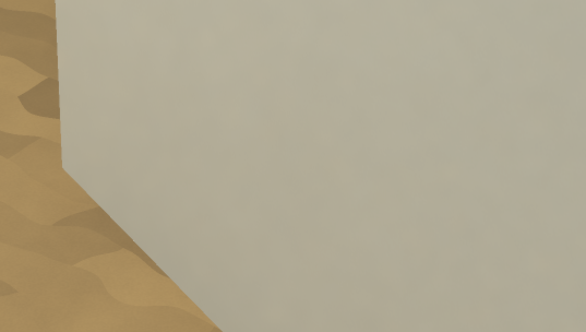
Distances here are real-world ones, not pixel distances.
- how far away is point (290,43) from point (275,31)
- 0.3 inches
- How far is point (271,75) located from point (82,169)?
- 5.8 inches
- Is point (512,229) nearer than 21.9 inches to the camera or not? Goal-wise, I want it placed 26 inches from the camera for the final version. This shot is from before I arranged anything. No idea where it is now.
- yes
